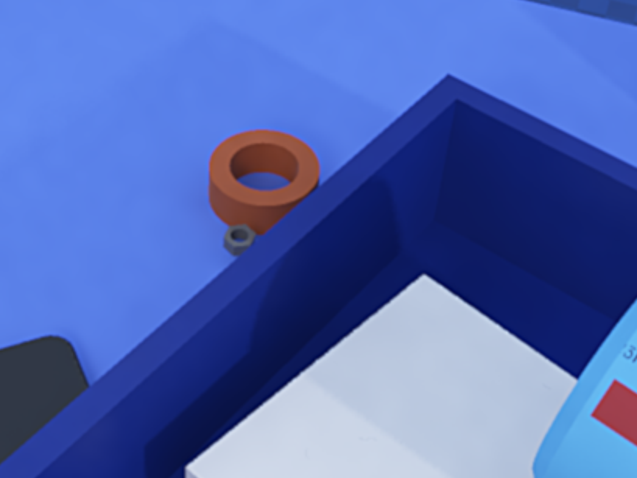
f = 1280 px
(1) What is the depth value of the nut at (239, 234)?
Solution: 57.4 cm
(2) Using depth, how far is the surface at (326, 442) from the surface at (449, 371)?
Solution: 5.6 cm
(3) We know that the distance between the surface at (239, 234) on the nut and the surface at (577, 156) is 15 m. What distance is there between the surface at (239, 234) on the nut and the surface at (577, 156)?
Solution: About 15.3 cm, going by the photo. Is 15 m a typo?
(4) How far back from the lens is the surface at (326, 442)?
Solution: 44.4 cm
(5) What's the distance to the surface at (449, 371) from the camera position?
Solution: 47 cm
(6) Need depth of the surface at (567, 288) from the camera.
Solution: 56 cm
